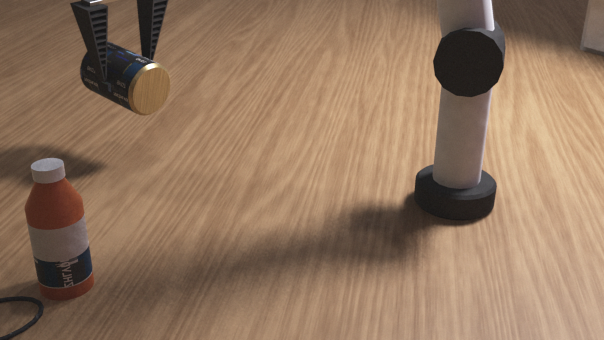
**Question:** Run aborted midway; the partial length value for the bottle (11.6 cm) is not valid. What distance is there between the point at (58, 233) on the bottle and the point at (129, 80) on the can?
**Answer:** about 29.6 cm

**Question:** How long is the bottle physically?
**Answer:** about 14.7 cm

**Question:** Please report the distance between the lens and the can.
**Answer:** about 91.7 cm

